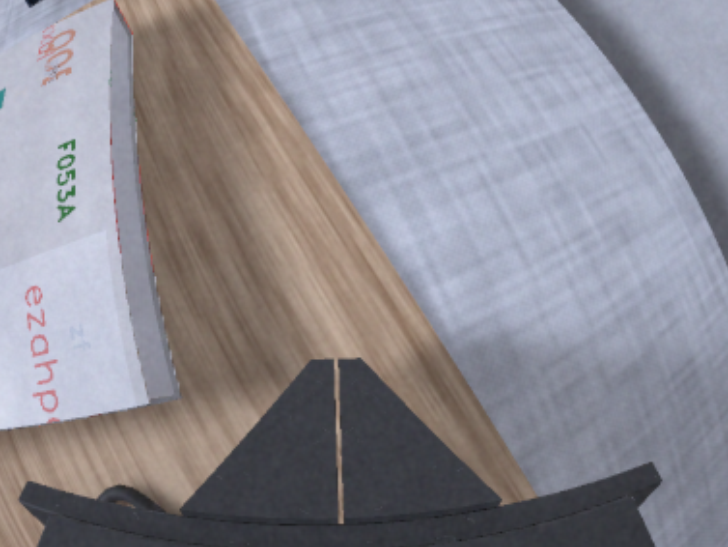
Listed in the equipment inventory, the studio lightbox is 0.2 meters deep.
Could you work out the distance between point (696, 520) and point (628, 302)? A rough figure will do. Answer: Somewhere around 0.11 meters.
